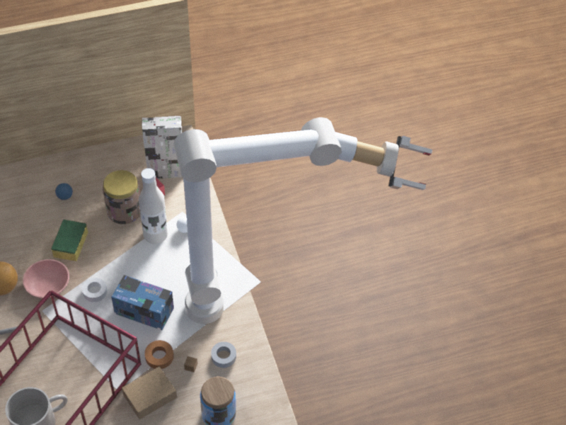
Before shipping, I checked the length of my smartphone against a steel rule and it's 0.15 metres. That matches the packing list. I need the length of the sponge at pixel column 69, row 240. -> about 0.1 metres
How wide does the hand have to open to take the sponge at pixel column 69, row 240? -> about 0.07 metres
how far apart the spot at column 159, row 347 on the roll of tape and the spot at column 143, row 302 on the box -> about 0.11 metres
